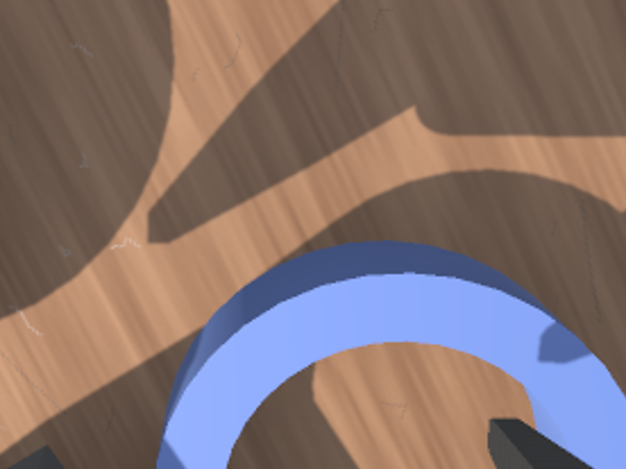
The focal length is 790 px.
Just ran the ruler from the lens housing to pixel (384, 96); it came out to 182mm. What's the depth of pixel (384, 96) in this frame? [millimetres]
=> 182mm.
